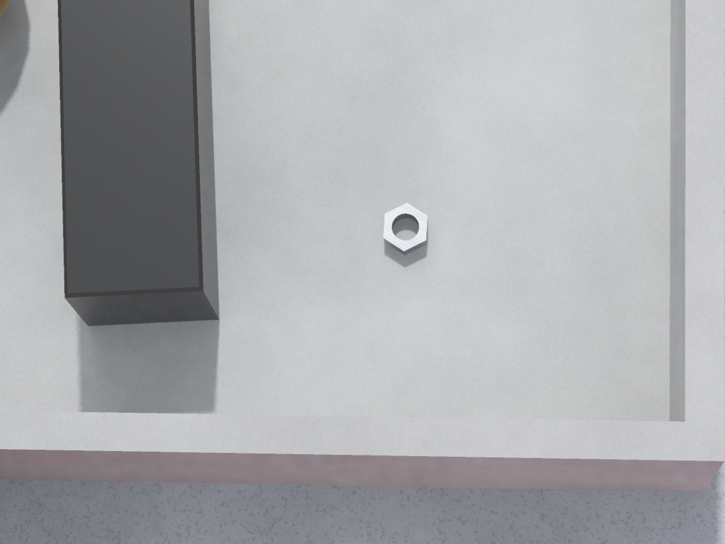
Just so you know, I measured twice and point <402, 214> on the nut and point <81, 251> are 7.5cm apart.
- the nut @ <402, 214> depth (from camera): 63.4cm
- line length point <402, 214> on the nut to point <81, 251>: 7.5cm
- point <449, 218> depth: 63.8cm
